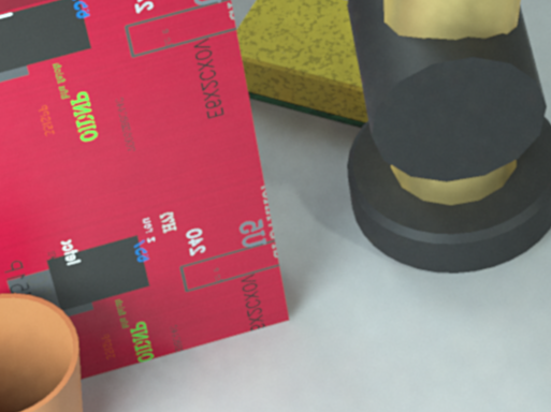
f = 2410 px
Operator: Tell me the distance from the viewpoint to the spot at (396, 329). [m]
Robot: The z-distance from the camera to the spot at (396, 329) is 1.4 m.
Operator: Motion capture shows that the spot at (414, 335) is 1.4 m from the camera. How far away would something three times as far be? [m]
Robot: That comes to 4.2 m.
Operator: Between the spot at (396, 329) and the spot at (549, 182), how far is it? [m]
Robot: Measured point to point, the spot at (549, 182) and the spot at (396, 329) are 0.13 m apart.
